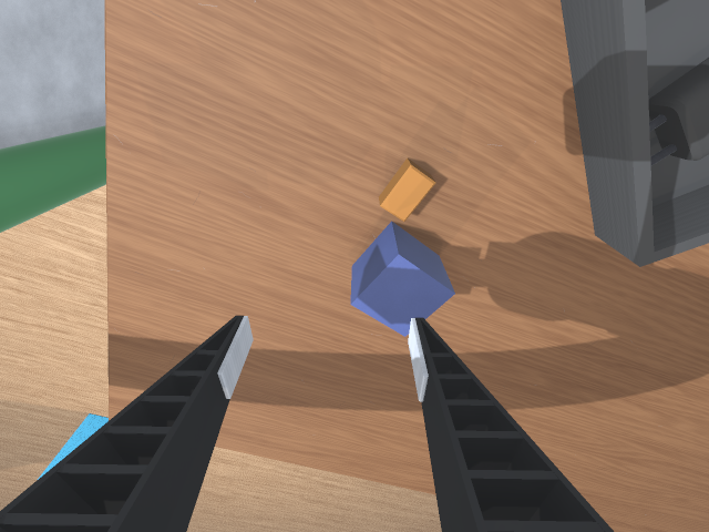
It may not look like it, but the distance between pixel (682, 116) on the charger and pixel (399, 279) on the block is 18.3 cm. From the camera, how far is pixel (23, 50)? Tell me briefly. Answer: 51.5 cm.
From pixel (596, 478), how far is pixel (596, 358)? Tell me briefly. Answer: Straight line: 27.1 cm.
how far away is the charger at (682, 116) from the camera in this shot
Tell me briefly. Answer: The depth is 17.5 cm.
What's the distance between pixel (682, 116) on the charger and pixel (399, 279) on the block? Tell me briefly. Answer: I get 18.3 cm.
